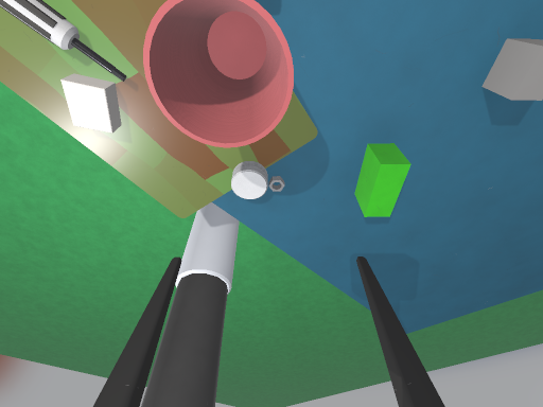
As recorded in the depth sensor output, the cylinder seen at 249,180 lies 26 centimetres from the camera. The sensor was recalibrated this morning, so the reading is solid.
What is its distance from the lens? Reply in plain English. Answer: The camera is 26 centimetres from the cylinder seen at 249,180.
